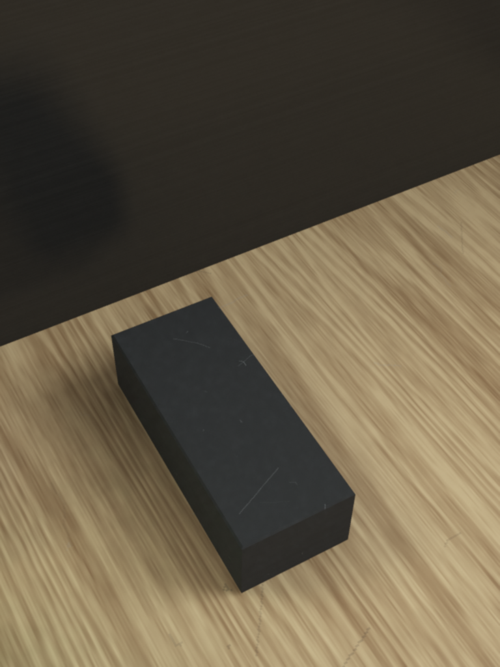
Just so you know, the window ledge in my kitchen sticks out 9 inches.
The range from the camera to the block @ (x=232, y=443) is 11.9 inches.
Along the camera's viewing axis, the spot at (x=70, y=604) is 11.6 inches out.
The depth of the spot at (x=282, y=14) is 12.9 inches.
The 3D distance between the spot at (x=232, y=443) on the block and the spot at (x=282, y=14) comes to 5.7 inches.
